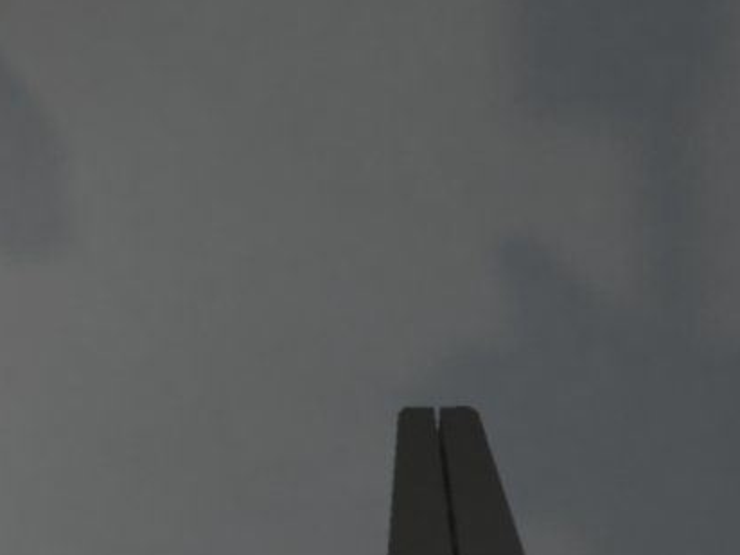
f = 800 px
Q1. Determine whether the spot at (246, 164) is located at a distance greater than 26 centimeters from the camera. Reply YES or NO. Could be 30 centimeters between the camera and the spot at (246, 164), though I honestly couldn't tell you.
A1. NO

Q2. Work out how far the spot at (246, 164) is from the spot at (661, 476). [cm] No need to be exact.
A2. roughly 20 centimeters

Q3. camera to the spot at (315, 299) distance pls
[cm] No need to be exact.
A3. The depth is 24 centimeters.

